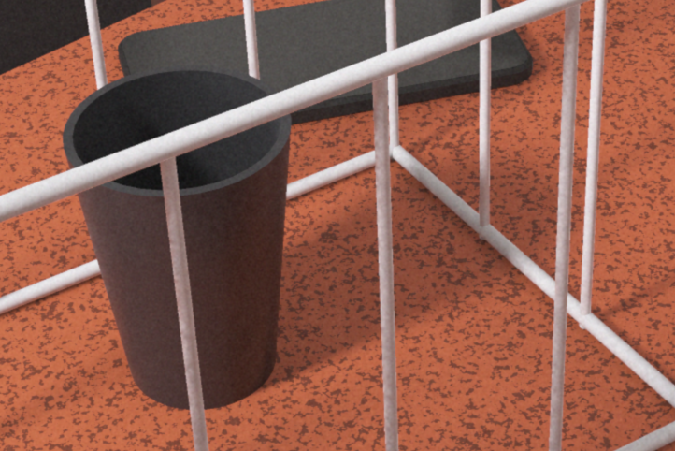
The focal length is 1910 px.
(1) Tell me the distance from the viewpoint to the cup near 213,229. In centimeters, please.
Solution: 55.1 cm
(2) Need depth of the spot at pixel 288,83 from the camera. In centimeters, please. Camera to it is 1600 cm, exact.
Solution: I think there's been a mix-up: it looks like 73.4 cm, not 1600 cm.
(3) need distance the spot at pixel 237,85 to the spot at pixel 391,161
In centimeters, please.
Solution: 13 cm
